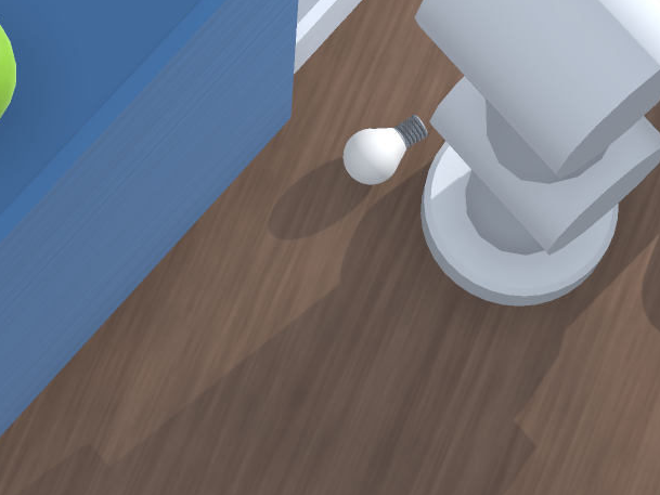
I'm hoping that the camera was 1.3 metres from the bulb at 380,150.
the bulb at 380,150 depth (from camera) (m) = 1.46
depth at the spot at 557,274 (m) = 1.45
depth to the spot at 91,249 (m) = 1.3
